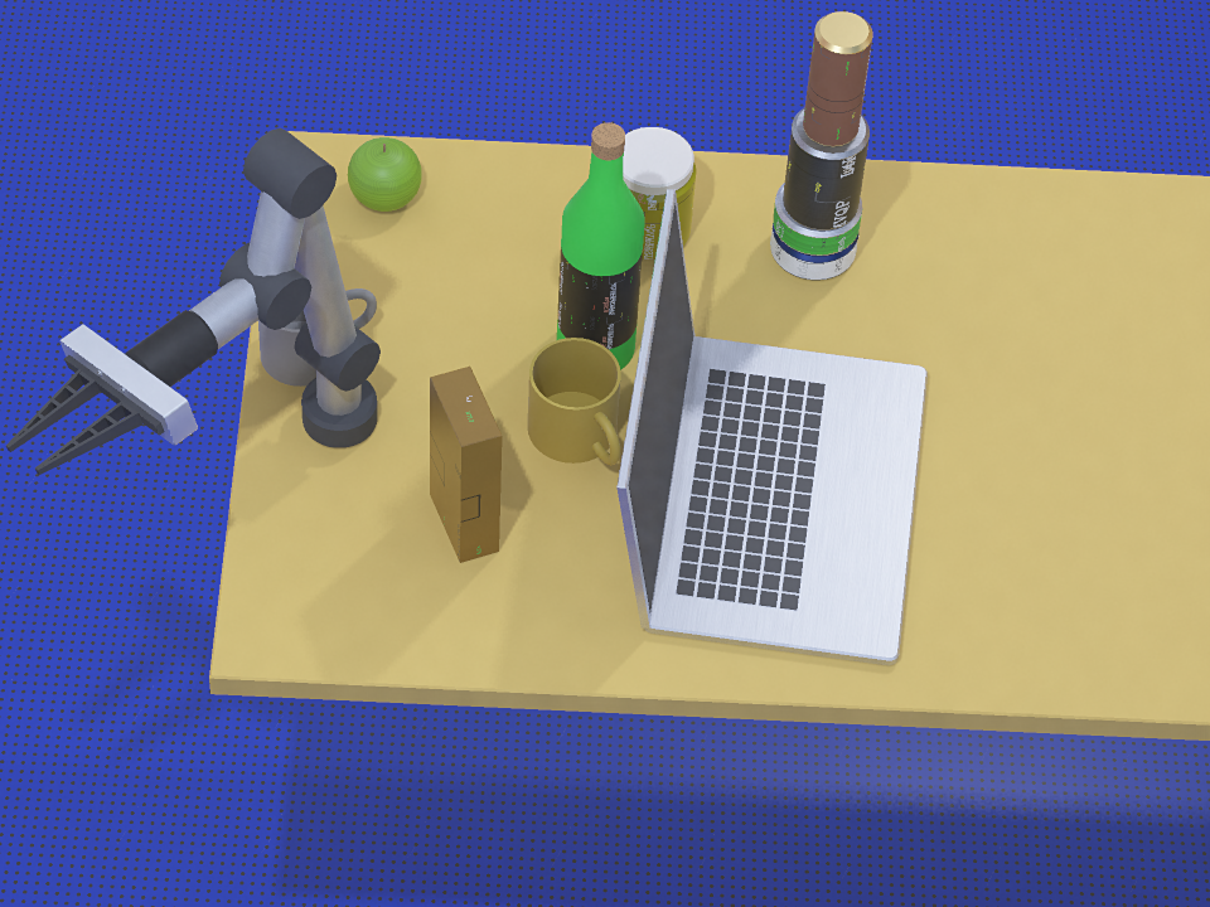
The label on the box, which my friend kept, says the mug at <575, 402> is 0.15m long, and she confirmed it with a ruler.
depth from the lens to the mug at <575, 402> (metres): 4.18
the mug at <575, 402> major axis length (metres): 0.15
